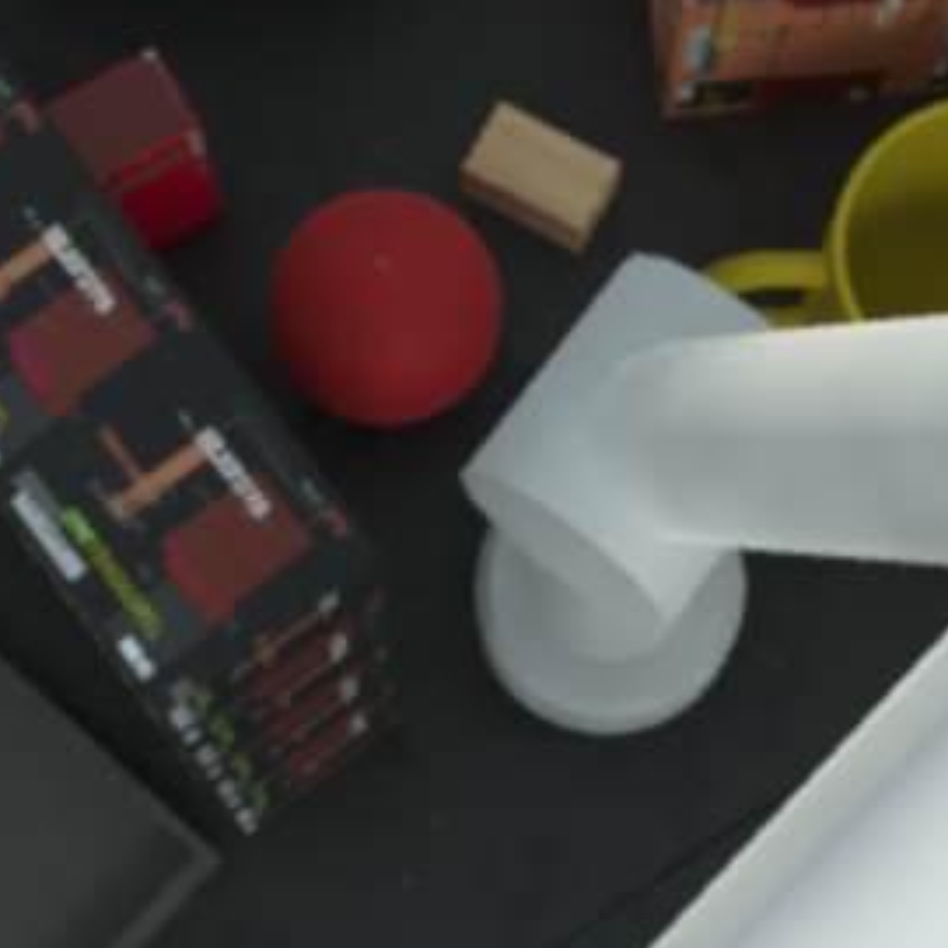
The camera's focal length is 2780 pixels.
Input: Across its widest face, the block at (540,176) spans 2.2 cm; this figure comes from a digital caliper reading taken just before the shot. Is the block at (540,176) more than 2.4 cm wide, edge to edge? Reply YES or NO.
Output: NO
